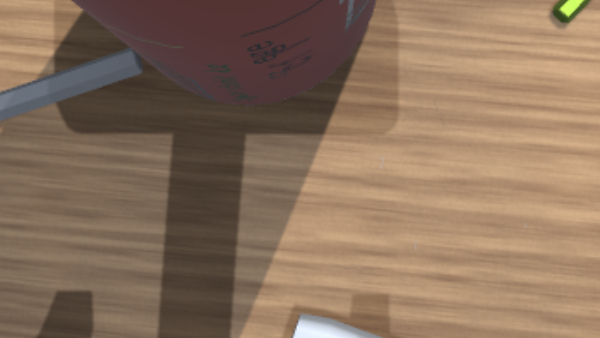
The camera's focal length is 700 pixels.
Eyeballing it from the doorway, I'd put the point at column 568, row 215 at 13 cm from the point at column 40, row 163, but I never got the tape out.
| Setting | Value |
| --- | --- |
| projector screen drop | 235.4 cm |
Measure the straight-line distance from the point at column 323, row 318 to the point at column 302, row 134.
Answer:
3.8 cm.
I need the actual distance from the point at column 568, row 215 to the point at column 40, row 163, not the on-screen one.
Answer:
11.1 cm.
